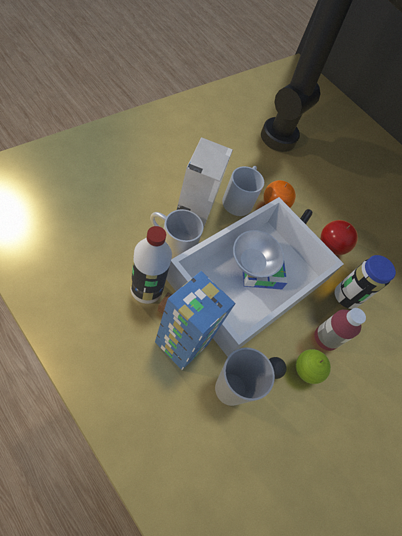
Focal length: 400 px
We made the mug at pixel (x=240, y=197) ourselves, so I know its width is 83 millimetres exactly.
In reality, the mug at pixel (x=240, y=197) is 83 millimetres wide.
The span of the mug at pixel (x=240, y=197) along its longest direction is 138 millimetres.
